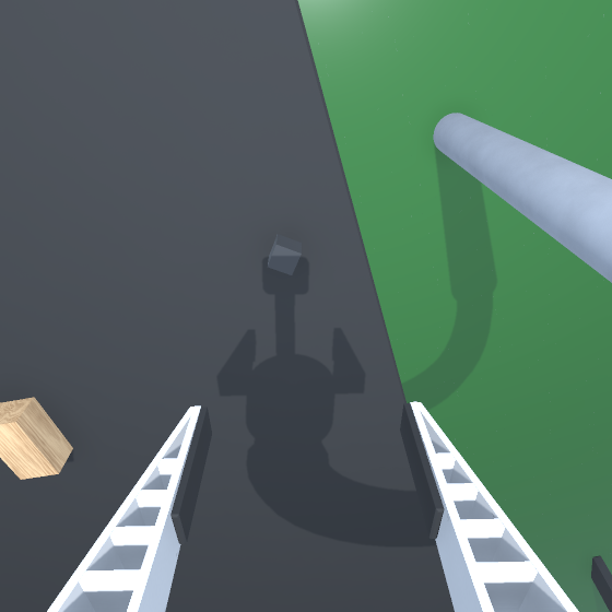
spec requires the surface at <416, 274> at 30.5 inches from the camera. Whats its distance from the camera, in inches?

46.8

